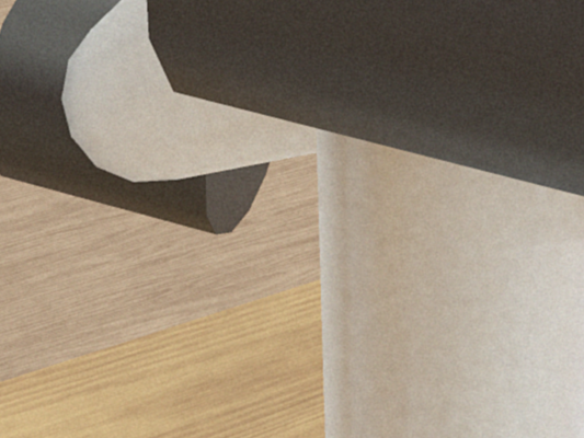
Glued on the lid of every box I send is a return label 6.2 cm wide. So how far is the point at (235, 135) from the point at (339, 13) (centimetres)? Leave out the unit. 18.2
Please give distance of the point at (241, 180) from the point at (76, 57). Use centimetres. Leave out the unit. 8.9
